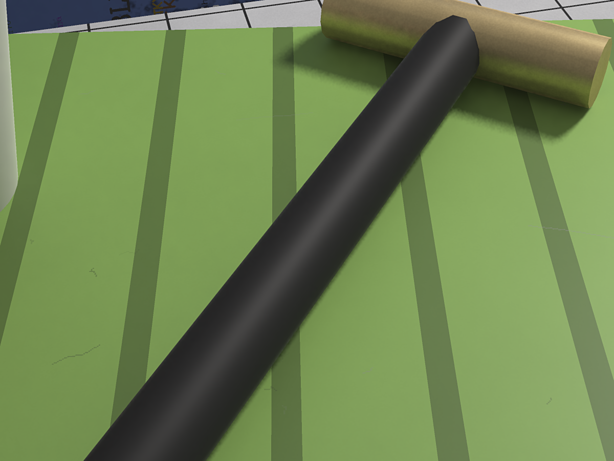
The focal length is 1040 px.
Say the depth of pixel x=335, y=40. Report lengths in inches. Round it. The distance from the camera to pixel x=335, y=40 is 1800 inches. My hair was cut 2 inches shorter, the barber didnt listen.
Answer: 1800 inches can't be right. It looks like about 17 inches.
